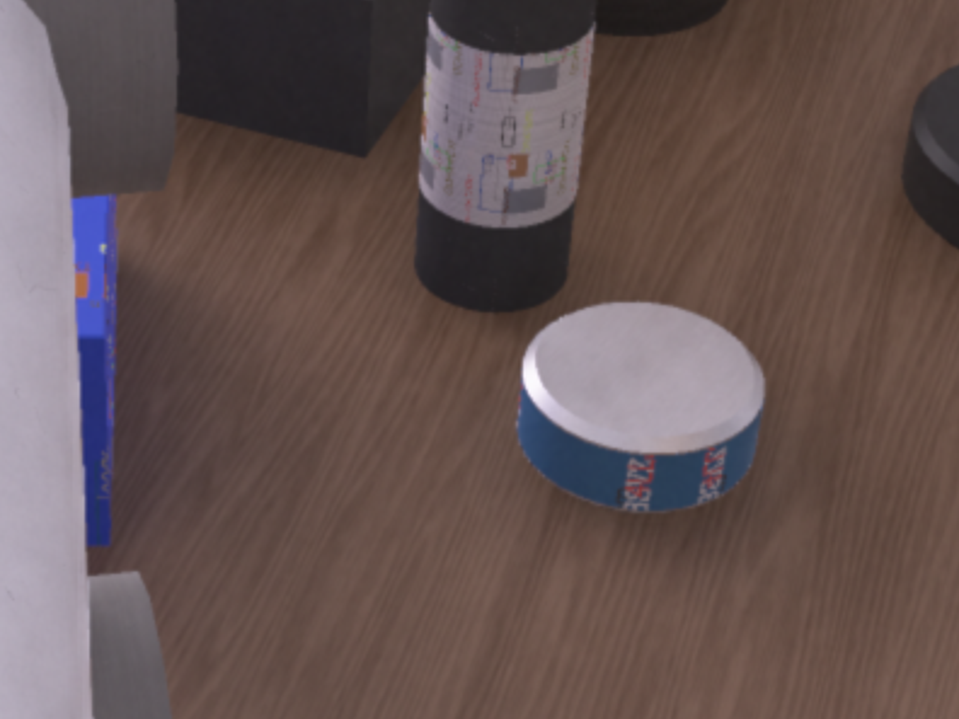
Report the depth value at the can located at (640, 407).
It's about 93.7 cm away.
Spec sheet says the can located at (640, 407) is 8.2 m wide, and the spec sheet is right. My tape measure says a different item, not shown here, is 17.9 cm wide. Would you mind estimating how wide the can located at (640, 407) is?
8.2 m can't be right. It looks like about 8.2 cm.
